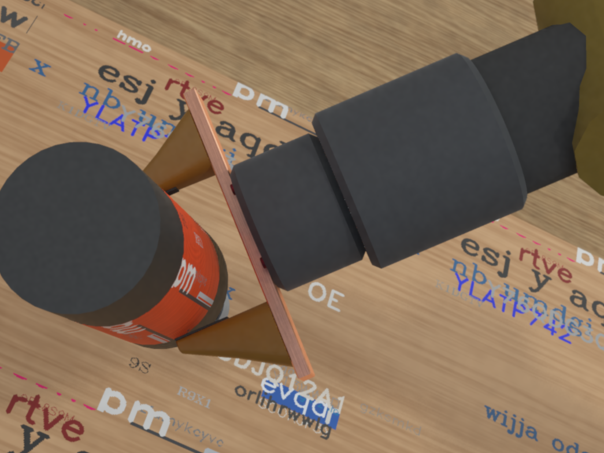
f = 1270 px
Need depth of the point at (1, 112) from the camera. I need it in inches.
35.6 in
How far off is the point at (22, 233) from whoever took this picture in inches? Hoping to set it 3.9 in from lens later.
17.1 in
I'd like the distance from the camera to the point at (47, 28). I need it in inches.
38.2 in
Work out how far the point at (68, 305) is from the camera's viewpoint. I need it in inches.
16.8 in
